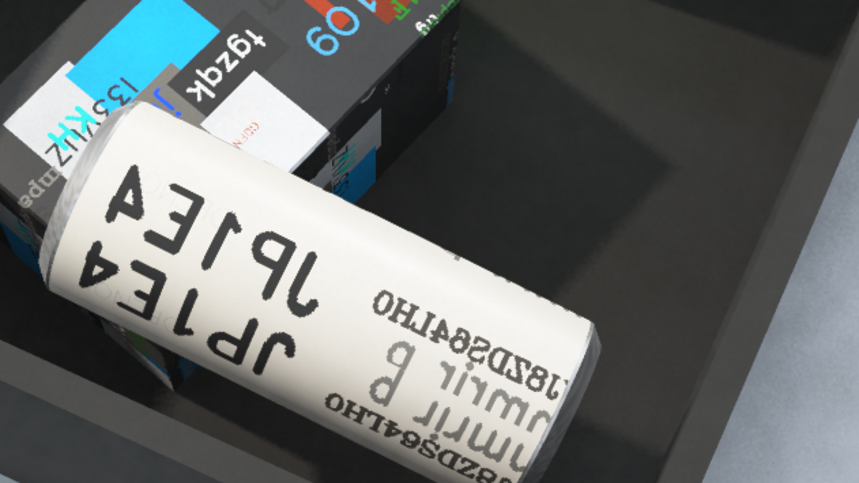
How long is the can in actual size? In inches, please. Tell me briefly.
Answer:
Around 5.2 inches long.
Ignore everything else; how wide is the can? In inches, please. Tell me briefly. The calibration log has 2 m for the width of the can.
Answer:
About 2 inches, going by the photo. Is 2 m a typo?
